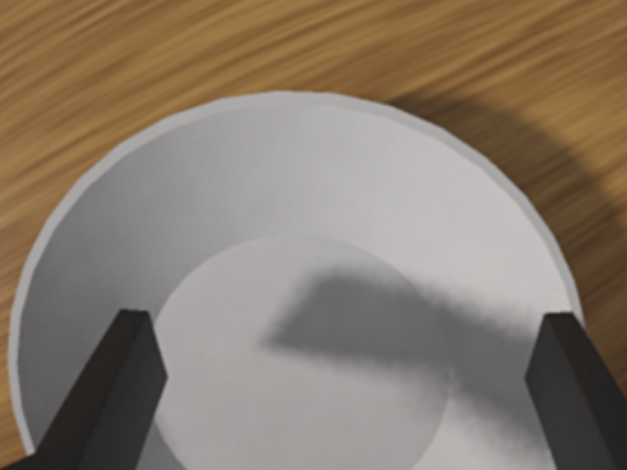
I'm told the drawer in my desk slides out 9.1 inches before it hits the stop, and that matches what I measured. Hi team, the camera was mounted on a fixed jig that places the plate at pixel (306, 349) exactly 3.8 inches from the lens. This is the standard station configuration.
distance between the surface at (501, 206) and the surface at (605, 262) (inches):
1.5
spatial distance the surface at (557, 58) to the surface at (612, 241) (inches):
1.7
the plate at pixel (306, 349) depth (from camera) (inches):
3.8
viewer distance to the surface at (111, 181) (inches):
3.2
